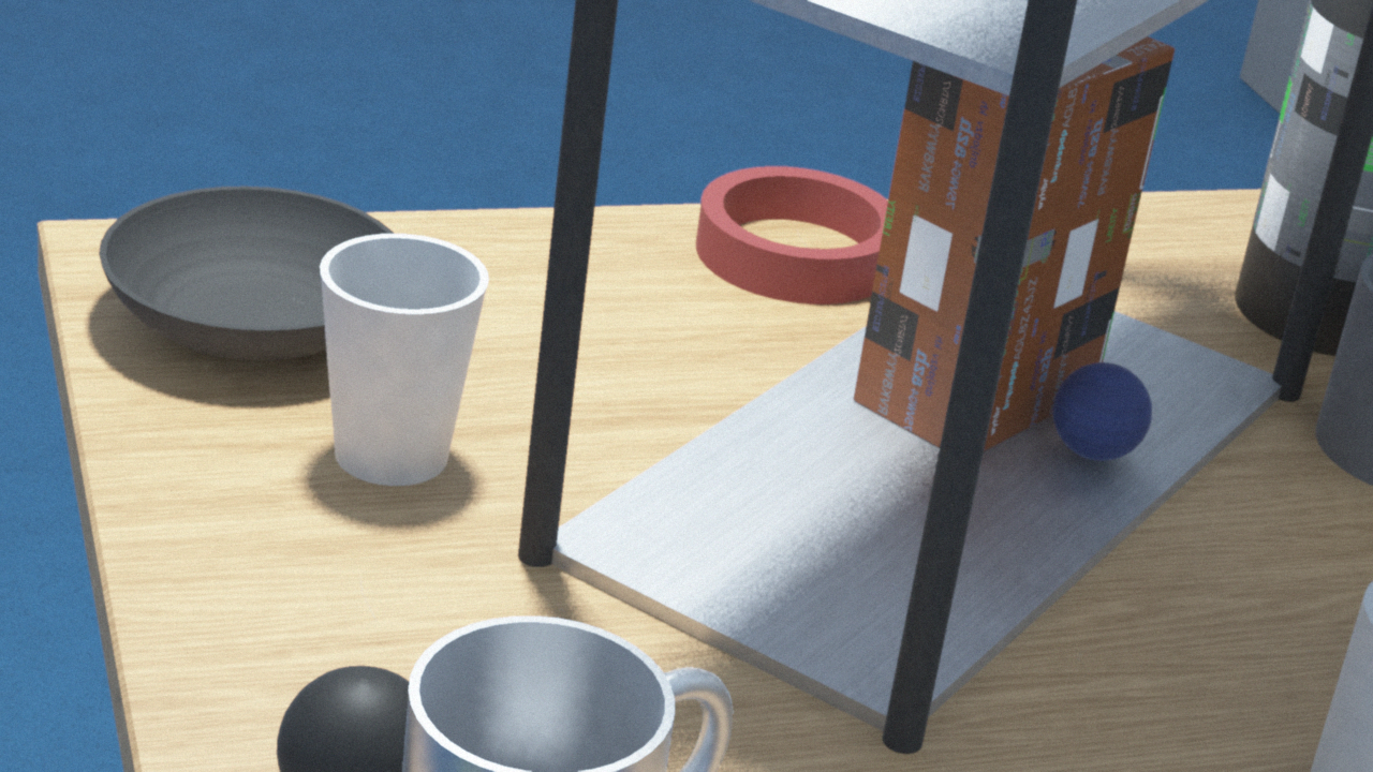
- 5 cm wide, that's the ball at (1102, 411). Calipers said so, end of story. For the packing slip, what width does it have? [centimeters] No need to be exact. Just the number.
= 5
